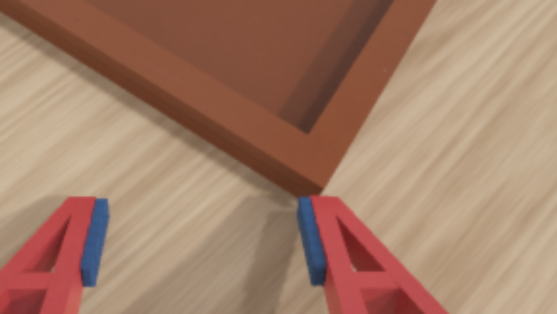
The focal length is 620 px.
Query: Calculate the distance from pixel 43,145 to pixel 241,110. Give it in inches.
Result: 1.5 inches
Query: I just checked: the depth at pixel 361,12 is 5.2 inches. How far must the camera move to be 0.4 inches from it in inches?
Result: 4.8 inches
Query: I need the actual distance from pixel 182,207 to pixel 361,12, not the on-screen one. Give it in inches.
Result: 2.2 inches
